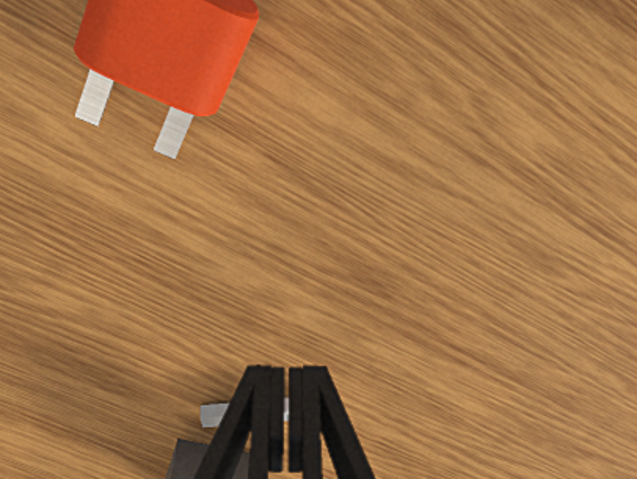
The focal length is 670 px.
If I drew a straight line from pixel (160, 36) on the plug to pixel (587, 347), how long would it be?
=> Approx. 0.183 m
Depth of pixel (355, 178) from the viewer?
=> Approx. 0.208 m
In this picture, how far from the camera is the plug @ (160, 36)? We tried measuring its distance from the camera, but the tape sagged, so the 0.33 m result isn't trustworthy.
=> Approx. 0.16 m
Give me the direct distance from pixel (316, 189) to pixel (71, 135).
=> Approx. 0.074 m
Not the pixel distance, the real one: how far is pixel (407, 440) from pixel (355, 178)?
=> Approx. 0.118 m
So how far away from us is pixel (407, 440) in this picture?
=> Approx. 0.268 m
